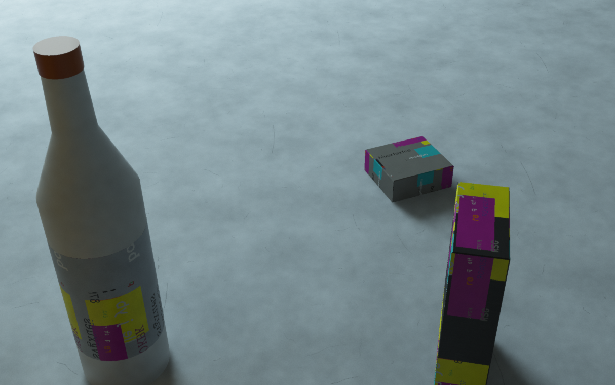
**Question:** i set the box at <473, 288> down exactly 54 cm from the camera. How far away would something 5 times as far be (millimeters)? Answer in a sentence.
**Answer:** That would be 2700 mm.

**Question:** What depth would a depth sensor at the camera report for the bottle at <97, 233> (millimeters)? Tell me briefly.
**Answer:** 532 mm.

